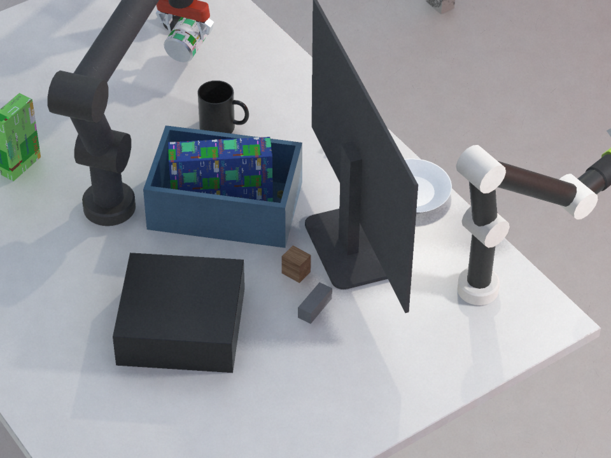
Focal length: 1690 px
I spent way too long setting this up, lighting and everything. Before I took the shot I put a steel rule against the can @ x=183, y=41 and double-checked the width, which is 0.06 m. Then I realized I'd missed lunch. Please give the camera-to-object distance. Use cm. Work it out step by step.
Physical span = 6.0 cm (from the question)
Opposite edges: (171, 31), (198, 49)
Span in the image = √((198 - 171)² + (49 - 31)²) = 32 px
Distance = focal length · physical span / span in the image = 1690 · 6.0 / 32 = 316.9 cm
